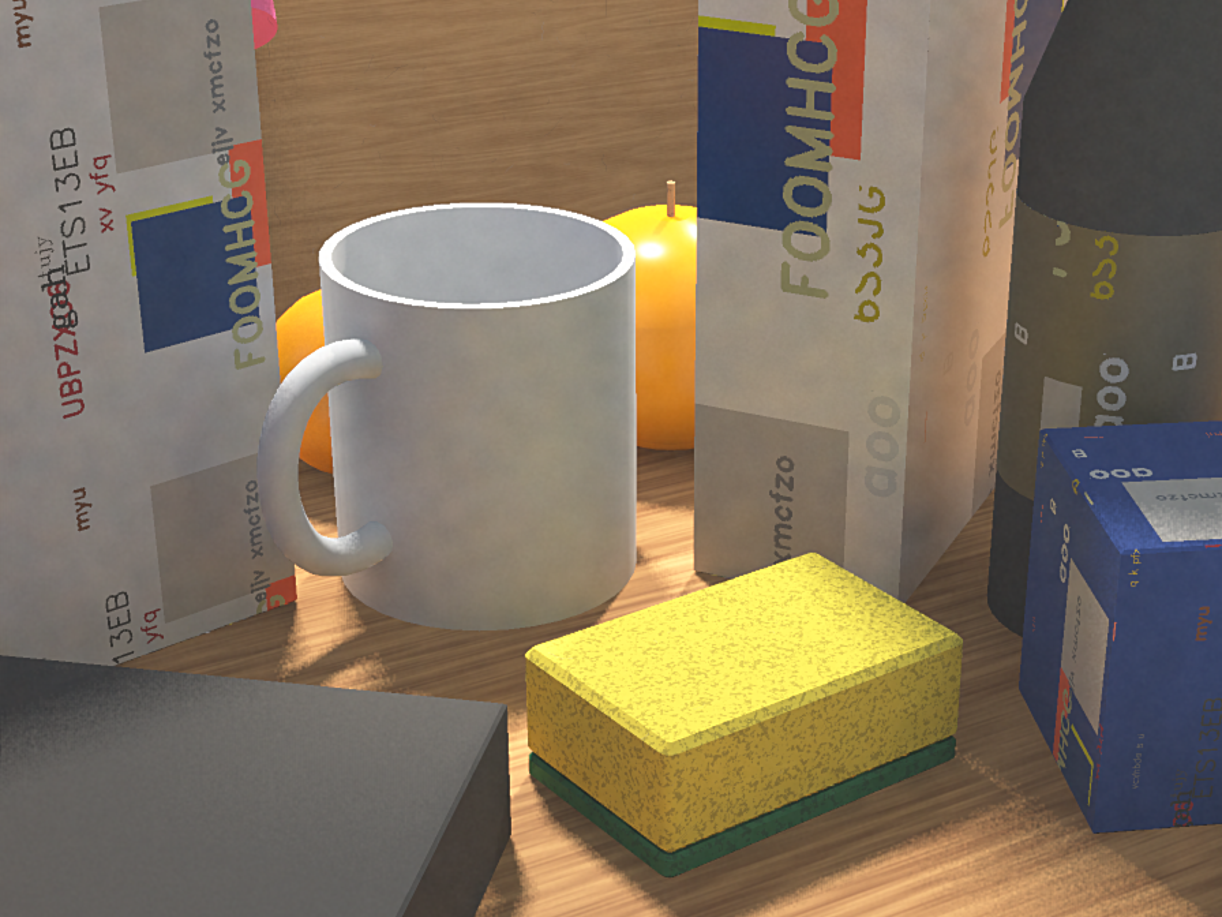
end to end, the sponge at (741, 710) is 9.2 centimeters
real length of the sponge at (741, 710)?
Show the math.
Actual span = 9.2 cm (your figure)
No estimate is needed, so the answer is 9.2 cm.
